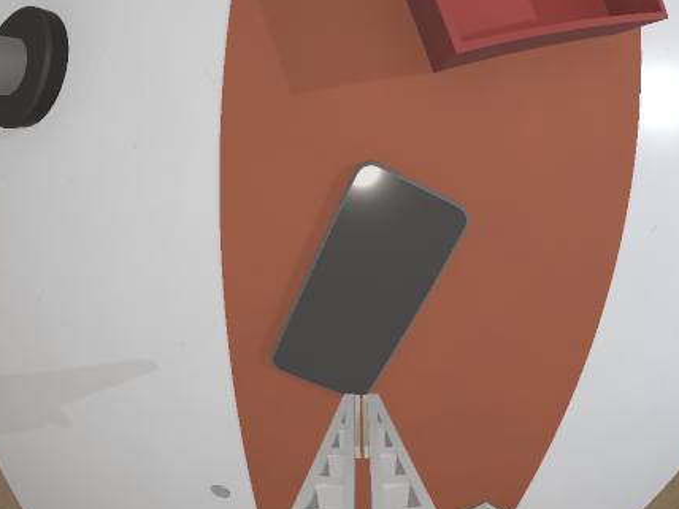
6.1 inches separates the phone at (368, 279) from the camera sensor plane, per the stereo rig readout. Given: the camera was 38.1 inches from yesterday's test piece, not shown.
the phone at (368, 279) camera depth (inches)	6.1
